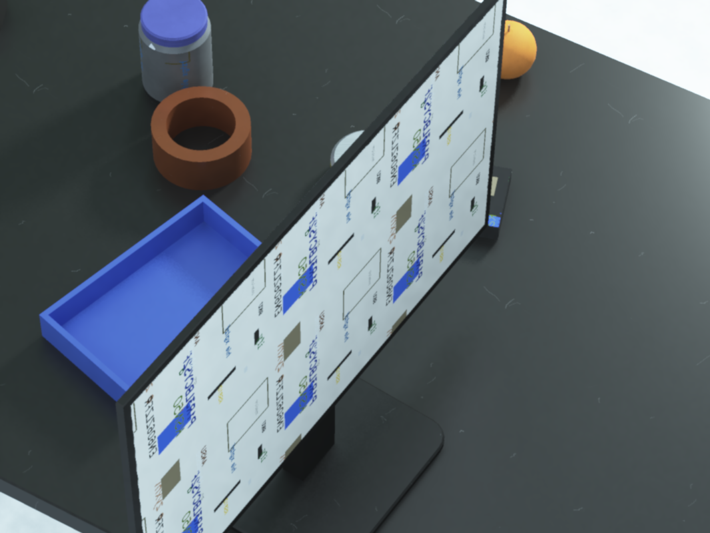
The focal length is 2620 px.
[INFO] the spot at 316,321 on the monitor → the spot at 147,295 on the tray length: 40 centimetres.
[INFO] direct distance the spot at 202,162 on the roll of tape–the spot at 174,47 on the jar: 13 centimetres.
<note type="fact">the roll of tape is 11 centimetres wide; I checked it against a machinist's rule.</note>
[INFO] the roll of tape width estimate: 11 centimetres.
